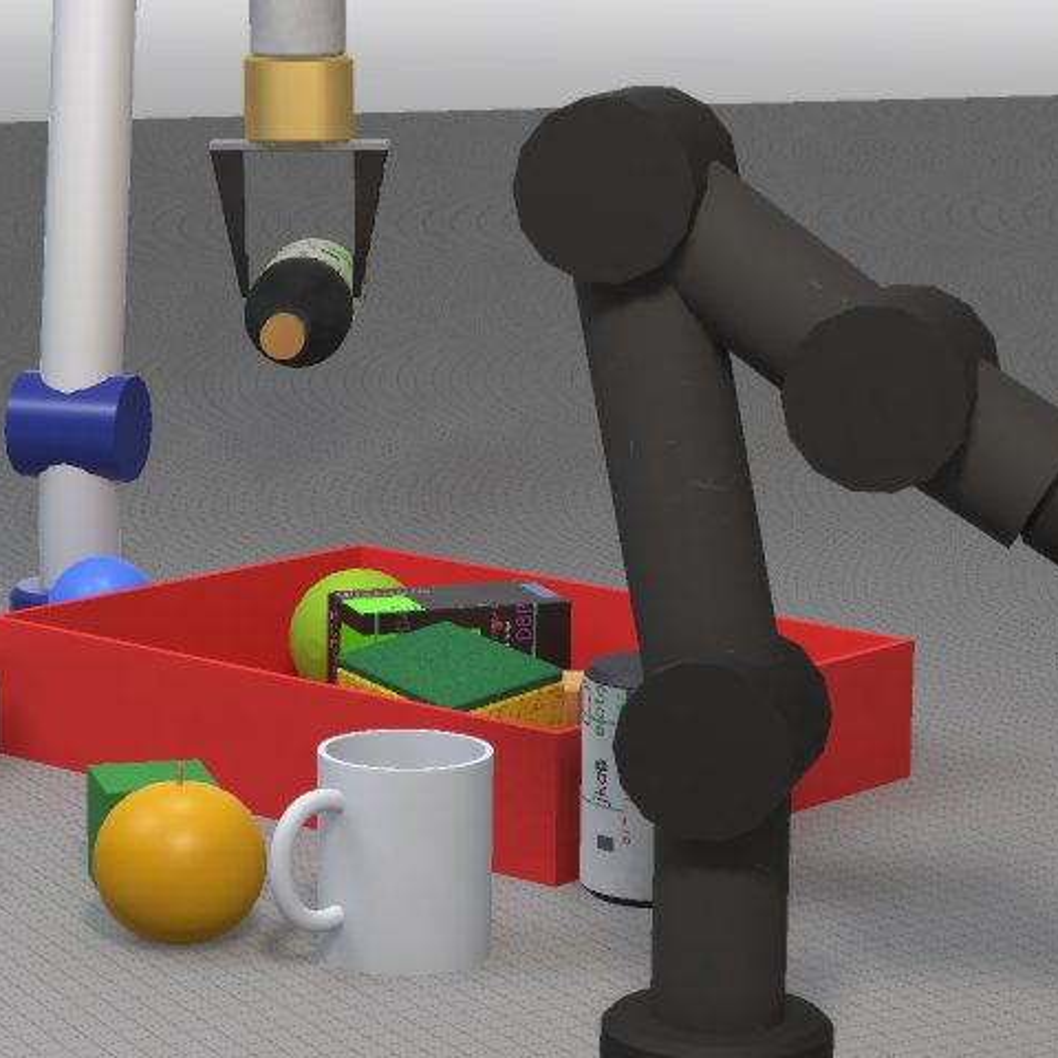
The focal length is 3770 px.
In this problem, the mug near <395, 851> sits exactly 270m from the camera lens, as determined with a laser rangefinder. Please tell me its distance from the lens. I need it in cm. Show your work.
270m can't be right, so I'll go by the picture.
Actual size ≈ 10.1 cm
Edges: (272, 850), (490, 854)
Size in the image = √((490 - 272)² + (854 - 850)²) = 218 px
Depth = focal length × actual size / size in the image = 3770 × 10.1 / 218 = 174.7 cm
